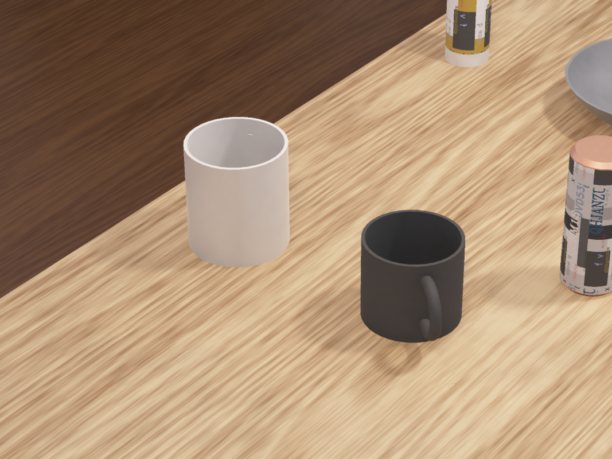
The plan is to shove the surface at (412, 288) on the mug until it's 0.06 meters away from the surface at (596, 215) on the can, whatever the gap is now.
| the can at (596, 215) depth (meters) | 1.47 |
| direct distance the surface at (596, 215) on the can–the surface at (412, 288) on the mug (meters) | 0.17 |
